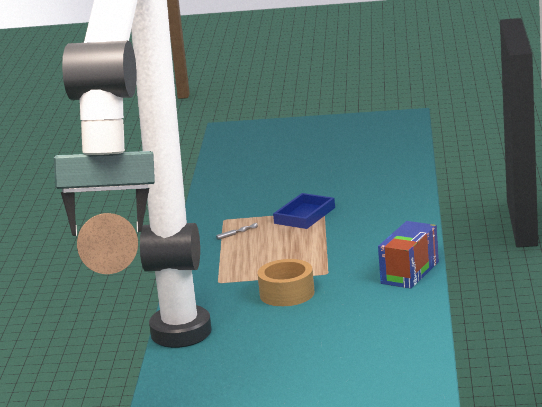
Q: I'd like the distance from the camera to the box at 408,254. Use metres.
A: Approx. 2.91 m.
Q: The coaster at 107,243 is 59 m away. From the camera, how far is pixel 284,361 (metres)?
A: Approx. 2.72 m.
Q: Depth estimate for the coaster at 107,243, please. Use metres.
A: Roughly 2.36 m. The 59 m figure must have the wrong number or unit.
